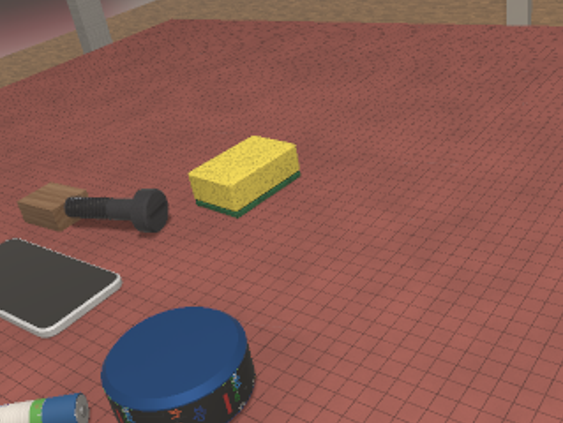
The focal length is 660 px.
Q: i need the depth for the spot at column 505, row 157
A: 584 millimeters
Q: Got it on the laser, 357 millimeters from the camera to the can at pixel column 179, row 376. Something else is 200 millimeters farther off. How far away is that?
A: 557 millimeters
